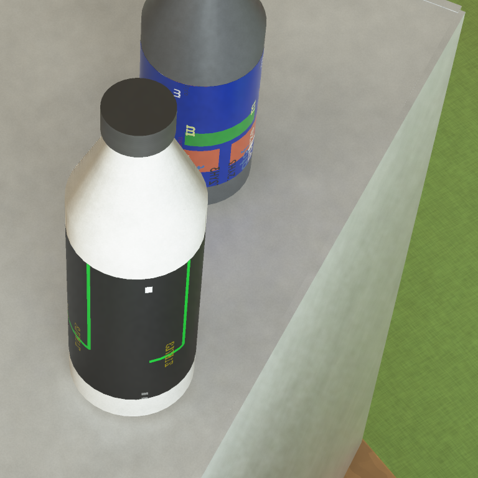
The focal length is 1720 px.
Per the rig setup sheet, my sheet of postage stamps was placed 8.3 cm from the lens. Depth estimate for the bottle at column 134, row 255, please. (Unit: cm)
Around 69.6 cm.
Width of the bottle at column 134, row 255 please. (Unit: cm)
5.8 cm wide.
